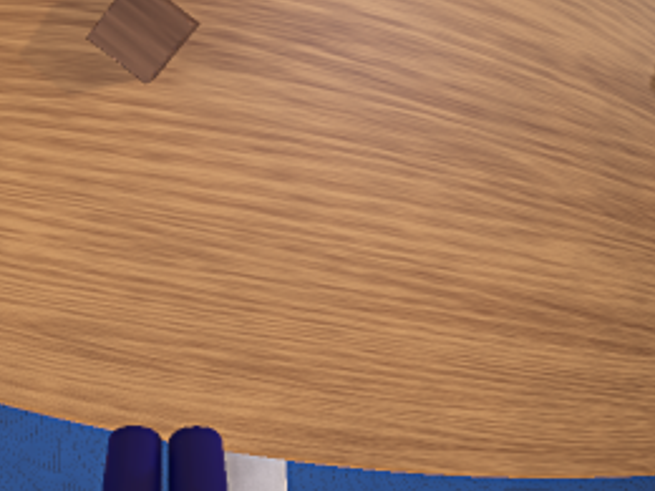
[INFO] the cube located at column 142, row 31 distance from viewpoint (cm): 15
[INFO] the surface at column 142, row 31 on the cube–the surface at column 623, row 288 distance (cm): 26
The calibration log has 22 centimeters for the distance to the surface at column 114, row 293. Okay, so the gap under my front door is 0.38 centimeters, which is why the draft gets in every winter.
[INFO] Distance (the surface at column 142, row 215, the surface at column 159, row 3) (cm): 9
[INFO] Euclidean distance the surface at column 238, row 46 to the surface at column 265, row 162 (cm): 5
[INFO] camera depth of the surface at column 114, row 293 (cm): 22
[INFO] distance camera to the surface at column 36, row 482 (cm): 126
